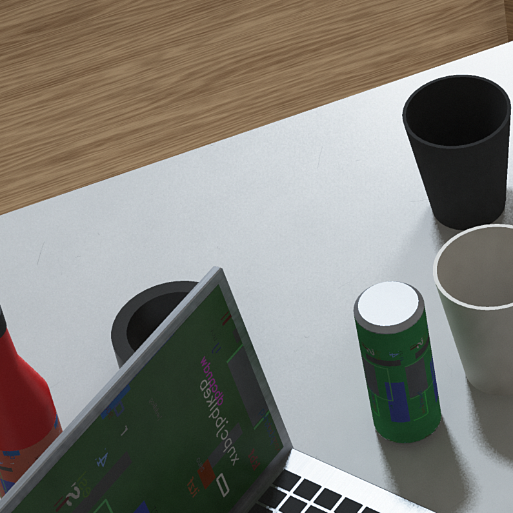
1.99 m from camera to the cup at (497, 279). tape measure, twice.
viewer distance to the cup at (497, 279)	1.99 m.
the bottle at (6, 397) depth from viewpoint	1.83 m.
